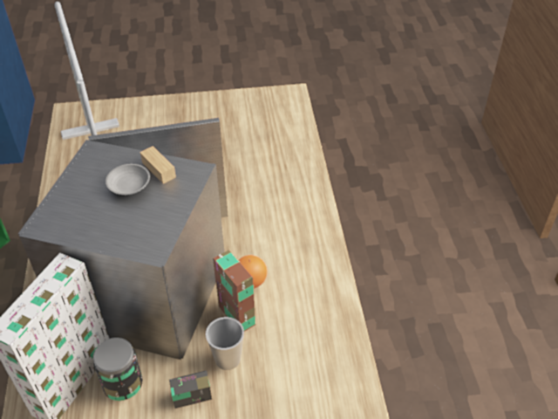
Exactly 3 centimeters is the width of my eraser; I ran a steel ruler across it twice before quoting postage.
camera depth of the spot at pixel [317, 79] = 351 centimeters
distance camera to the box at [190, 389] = 135 centimeters
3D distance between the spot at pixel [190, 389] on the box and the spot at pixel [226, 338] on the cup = 14 centimeters
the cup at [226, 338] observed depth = 145 centimeters
